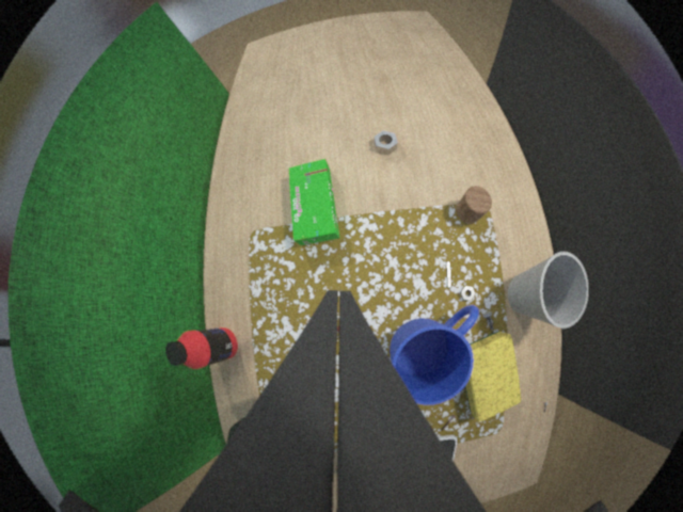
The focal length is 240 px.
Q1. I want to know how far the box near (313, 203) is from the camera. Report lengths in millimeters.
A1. 304 mm

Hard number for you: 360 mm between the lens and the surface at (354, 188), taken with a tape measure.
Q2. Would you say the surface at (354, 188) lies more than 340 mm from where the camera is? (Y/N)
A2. Y

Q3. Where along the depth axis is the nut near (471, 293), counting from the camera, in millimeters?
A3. 293 mm

